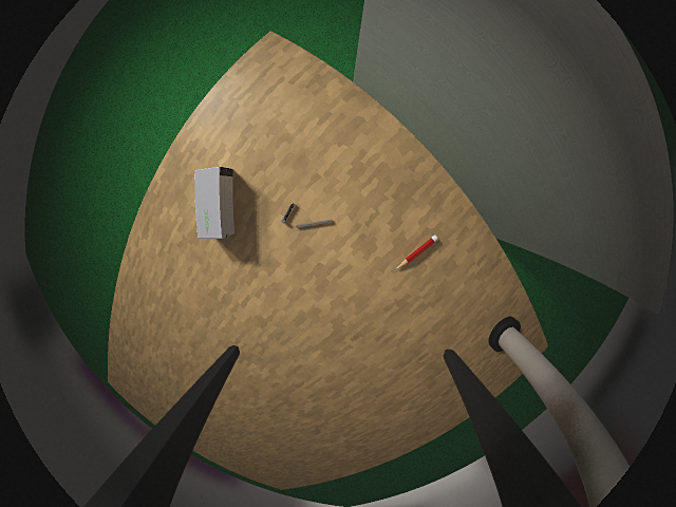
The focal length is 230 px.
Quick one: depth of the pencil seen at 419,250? That's 14 in.
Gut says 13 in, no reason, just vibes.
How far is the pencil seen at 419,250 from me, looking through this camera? Maybe 14 in.
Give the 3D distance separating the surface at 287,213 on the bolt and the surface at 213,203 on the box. Close to 5 in.
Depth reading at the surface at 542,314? Approximately 52 in.
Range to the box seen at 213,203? About 12 in from the camera.
